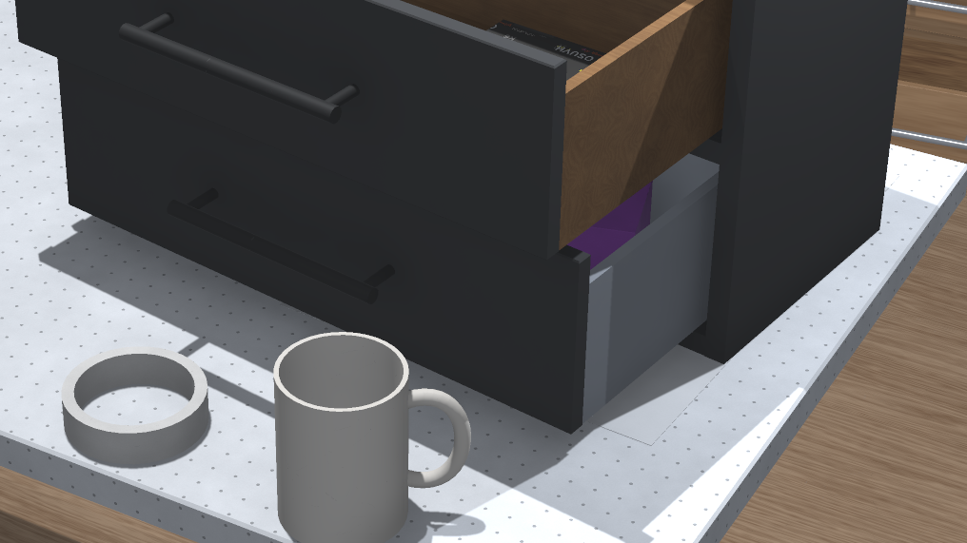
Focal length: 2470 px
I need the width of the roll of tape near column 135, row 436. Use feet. 0.3ft
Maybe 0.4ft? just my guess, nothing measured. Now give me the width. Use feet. 0.3ft
